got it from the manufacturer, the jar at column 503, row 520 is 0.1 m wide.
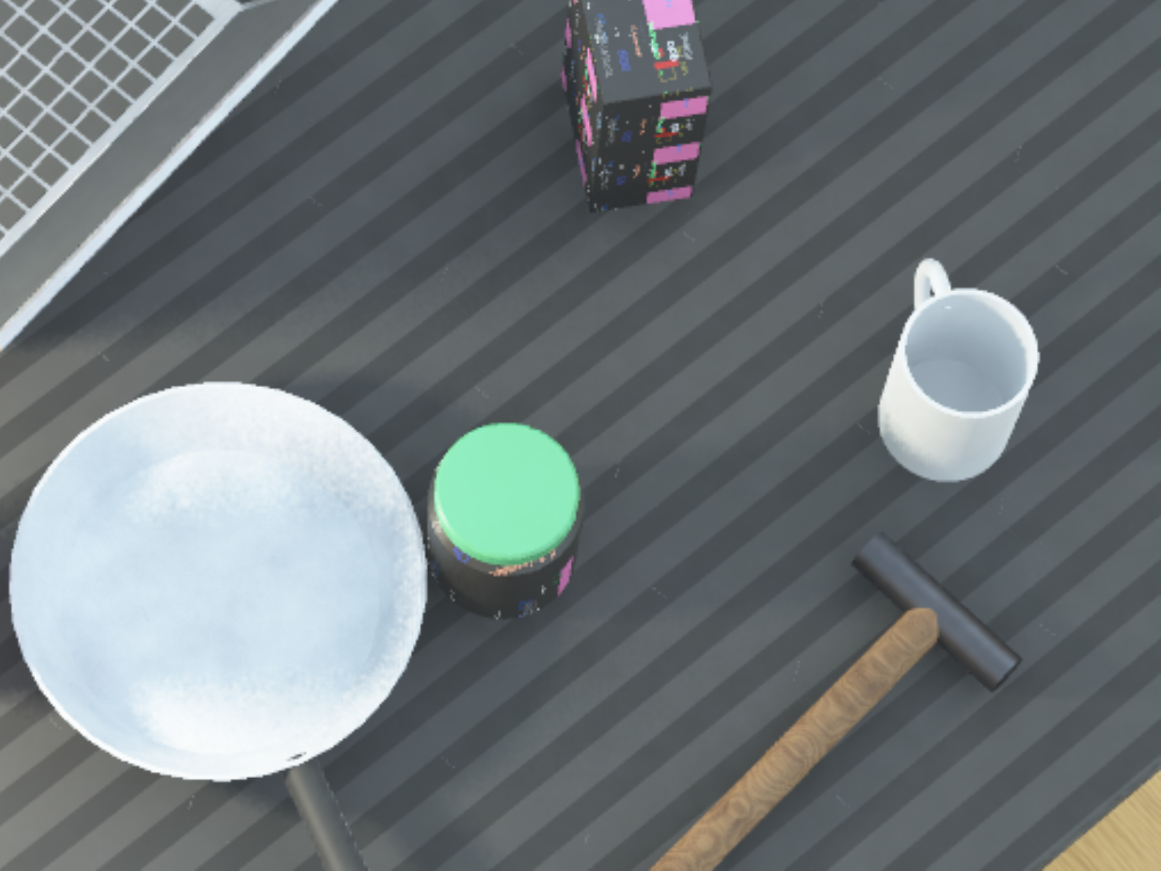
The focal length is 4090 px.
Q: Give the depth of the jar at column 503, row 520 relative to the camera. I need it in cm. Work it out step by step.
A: Actual size = 10.0 cm (your figure)
Opposite edges: (428, 521), (581, 521)
Size in pixels = 581 − 428 = 153 px
Distance = focal length × actual size / size in pixels = 4090 × 10.0 / 153 = 267.3 cm
